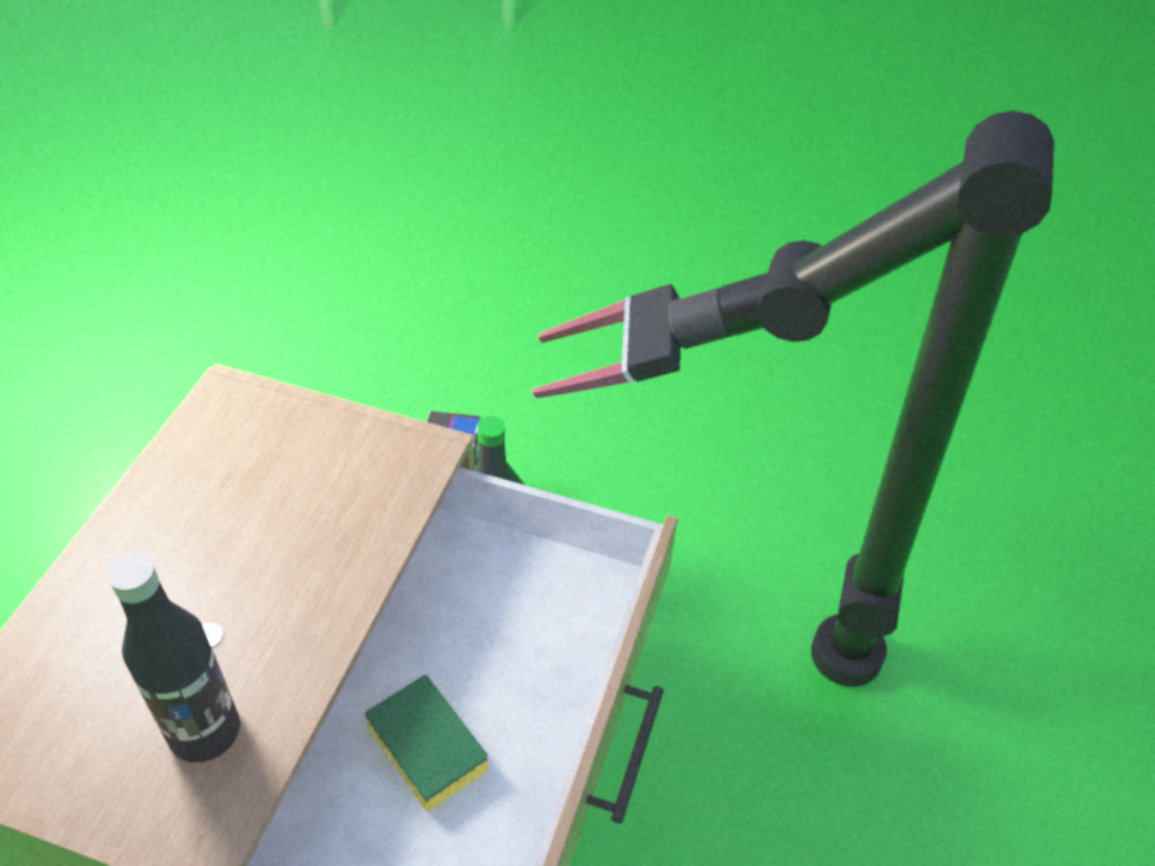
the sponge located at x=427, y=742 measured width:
7 cm
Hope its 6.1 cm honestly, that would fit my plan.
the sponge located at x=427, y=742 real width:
7 cm
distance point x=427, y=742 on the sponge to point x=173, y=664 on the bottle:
27.7 cm
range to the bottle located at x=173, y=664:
80.7 cm
